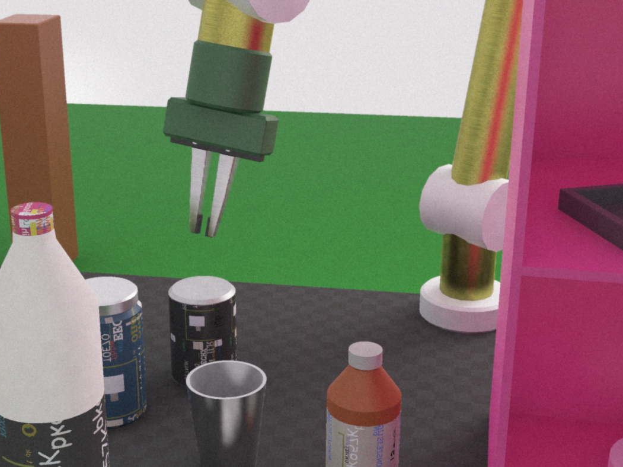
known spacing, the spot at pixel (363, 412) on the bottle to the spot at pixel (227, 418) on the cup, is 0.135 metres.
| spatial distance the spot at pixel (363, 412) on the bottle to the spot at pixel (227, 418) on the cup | 0.135 metres |
